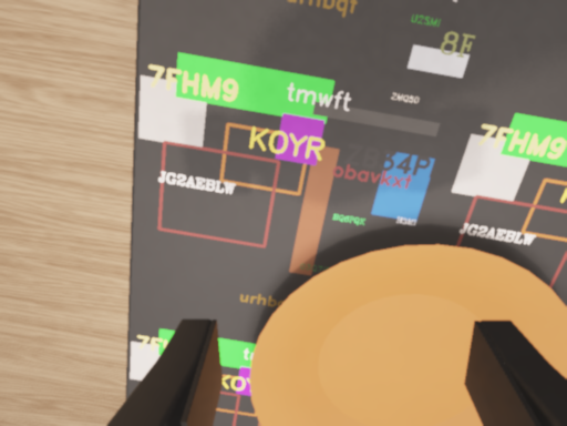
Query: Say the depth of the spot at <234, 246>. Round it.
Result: about 10 in
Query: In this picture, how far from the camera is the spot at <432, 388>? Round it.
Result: about 11 in
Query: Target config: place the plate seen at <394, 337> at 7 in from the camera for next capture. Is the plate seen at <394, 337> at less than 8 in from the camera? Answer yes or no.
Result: no
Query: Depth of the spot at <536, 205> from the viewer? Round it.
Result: about 9 in
